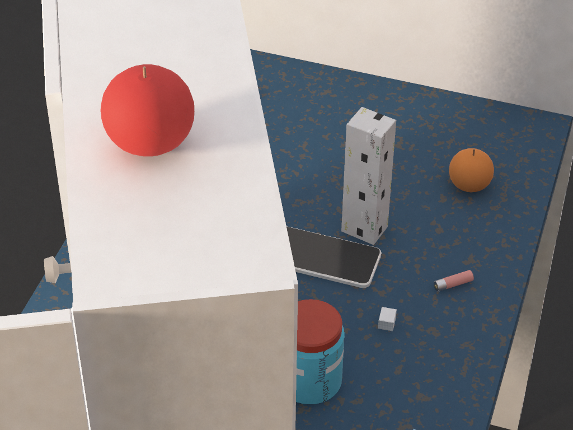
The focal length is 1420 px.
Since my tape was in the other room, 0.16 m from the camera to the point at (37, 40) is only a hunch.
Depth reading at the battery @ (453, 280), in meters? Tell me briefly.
Around 1.782 m.
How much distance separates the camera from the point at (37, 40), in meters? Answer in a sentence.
The point at (37, 40) sits about 3.346 m away.
